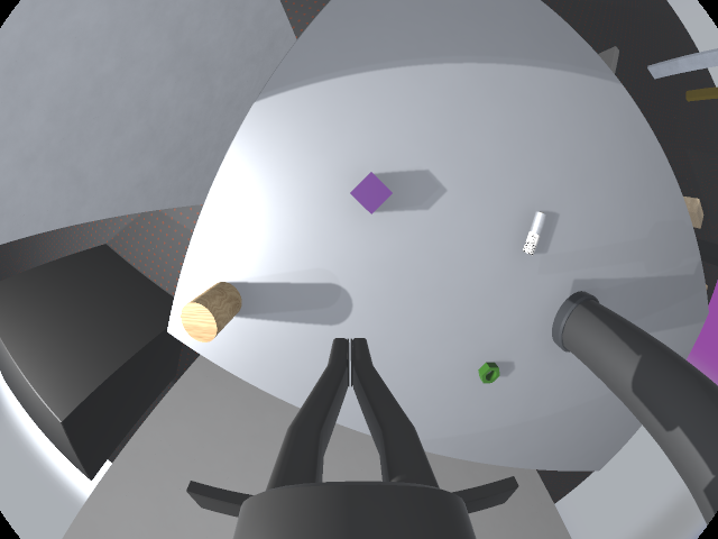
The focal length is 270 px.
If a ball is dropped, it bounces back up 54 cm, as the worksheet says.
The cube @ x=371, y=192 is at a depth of 23.3 cm.
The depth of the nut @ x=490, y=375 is 31.5 cm.
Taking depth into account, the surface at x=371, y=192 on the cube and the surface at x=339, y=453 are 58 cm apart.
